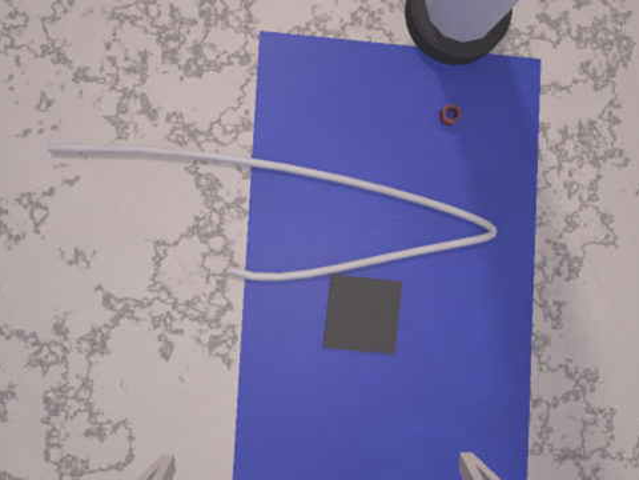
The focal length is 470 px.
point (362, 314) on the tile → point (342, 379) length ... 6 cm.
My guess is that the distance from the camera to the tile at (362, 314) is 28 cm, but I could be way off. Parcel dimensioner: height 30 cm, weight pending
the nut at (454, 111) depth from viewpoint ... 41 cm.
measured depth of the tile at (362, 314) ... 39 cm.
